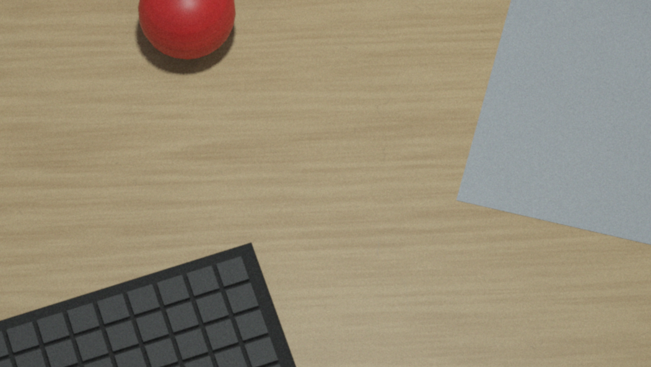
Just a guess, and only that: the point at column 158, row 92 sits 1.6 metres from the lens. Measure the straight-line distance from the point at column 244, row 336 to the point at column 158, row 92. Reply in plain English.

Straight-line distance, the point at column 244, row 336 to the point at column 158, row 92: 0.19 metres.

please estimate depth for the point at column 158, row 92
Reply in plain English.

The distance between the lens and the point at column 158, row 92 is 1.57 metres.

